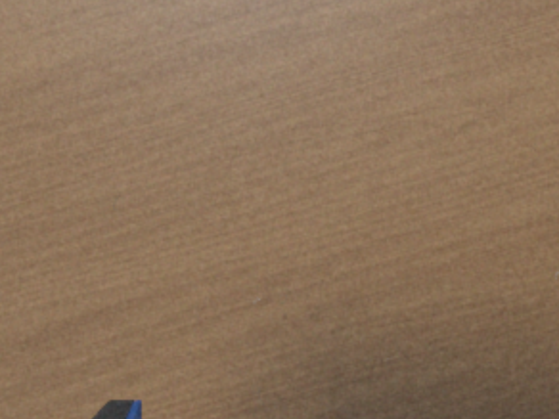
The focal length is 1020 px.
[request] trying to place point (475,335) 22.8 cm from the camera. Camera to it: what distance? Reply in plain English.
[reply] The camera sees point (475,335) at a depth of 24.5 cm.
